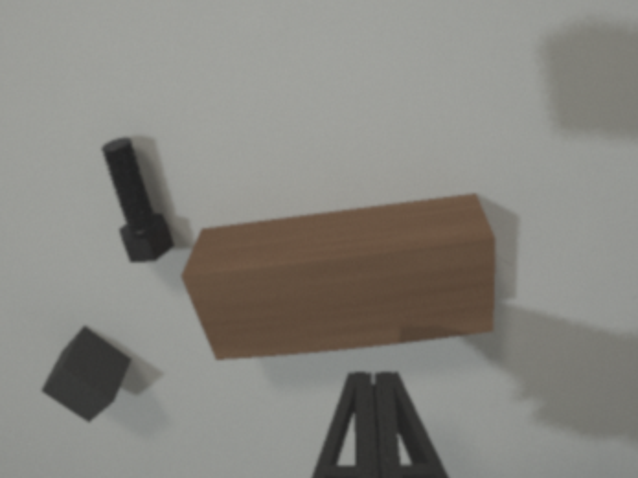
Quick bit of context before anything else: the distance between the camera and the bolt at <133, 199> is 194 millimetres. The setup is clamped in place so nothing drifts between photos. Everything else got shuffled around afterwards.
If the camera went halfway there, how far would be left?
97 millimetres.

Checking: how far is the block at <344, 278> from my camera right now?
186 millimetres.

